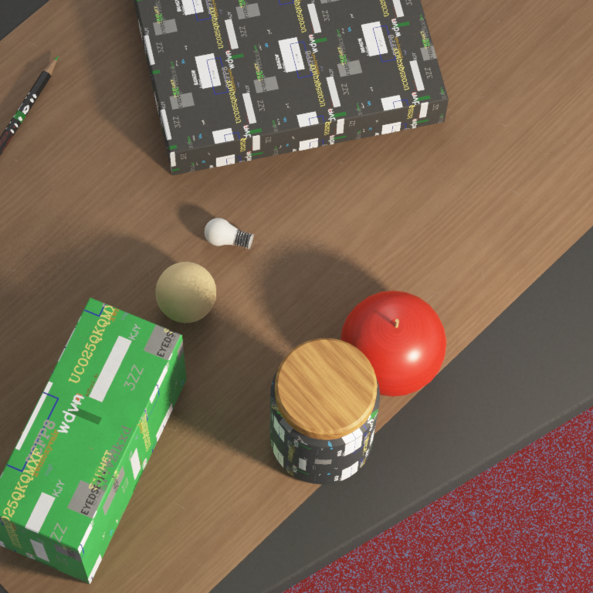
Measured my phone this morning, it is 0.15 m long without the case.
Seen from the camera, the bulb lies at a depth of 1.42 m.
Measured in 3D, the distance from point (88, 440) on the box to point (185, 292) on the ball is 0.14 m.
